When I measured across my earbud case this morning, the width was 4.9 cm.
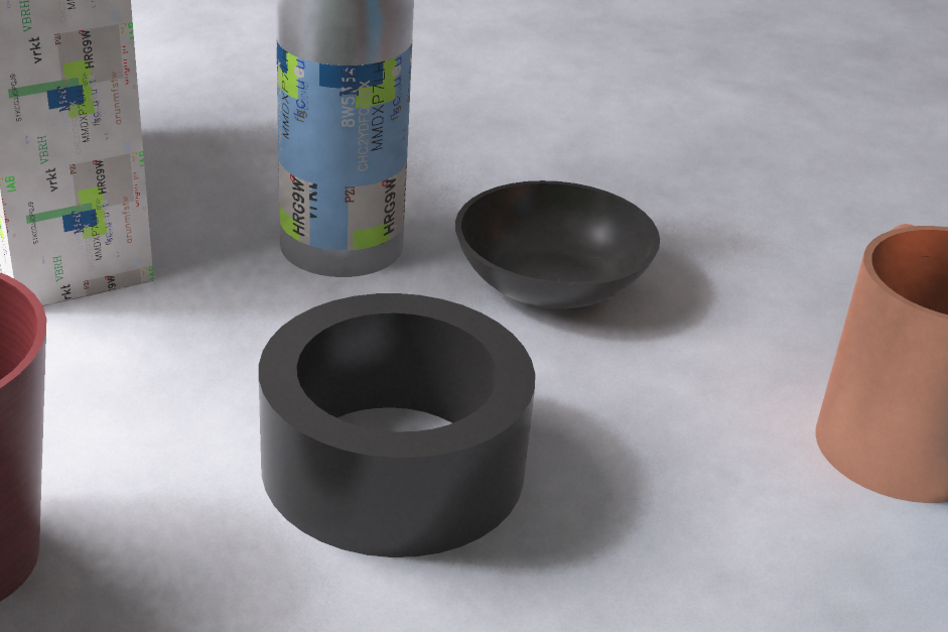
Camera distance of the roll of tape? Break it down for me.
Actual size ≈ 10.0 cm
Opposite edges: (260, 425), (530, 425)
Size in the image = 530 - 260 = 270 px
Focal length ≈ 1410 px
Distance = focal length * actual size / size in the image = 1410 * 10.0 / 270 = 52.2 cm
